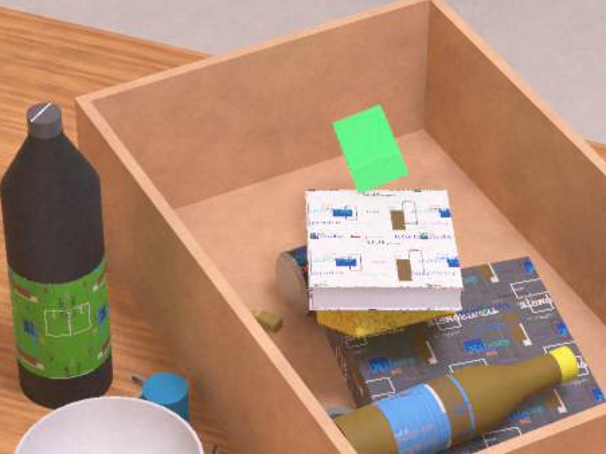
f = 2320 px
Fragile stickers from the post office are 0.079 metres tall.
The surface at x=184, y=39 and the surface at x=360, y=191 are 2 metres apart.
